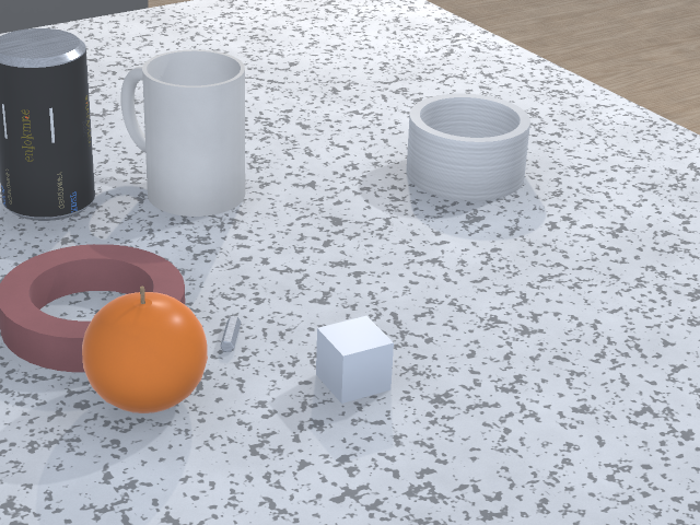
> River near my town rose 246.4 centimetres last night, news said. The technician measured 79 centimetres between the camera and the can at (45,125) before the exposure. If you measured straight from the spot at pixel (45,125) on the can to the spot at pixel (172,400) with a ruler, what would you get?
Roughly 22.3 centimetres
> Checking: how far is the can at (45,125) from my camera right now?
79 centimetres
